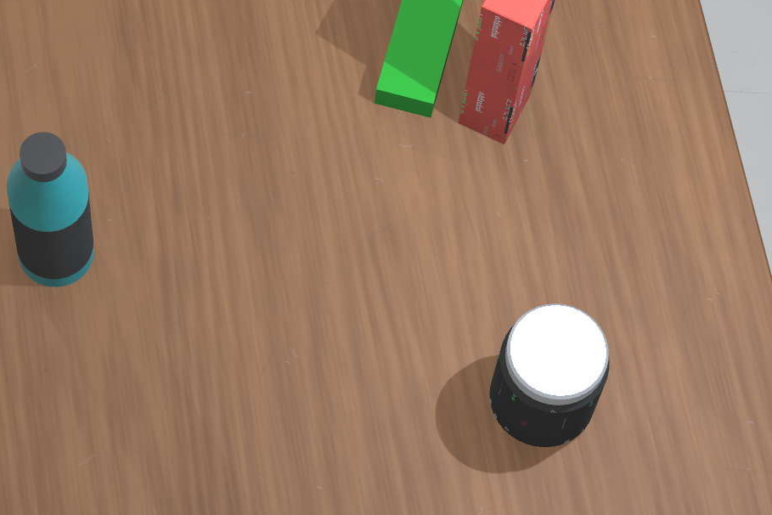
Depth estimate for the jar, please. 175 cm
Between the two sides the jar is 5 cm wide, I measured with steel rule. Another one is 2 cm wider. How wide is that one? 7 cm
